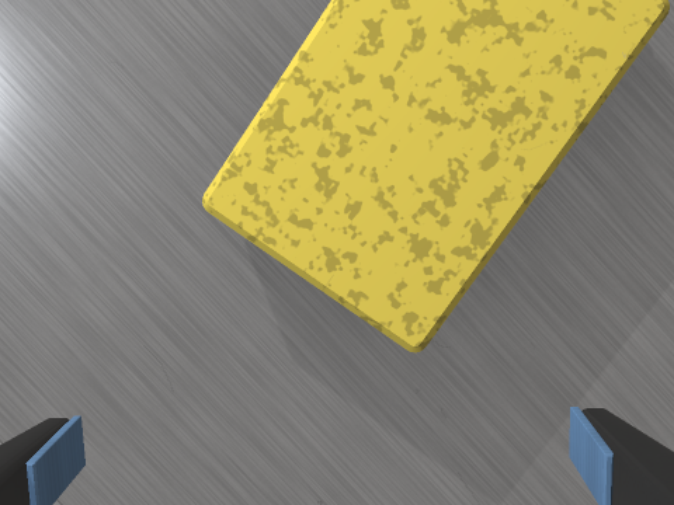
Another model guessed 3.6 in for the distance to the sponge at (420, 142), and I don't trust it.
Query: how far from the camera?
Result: 7.3 in.
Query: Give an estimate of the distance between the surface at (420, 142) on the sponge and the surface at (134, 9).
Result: 3.7 in.
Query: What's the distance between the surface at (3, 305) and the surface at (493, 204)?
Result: 5.8 in.
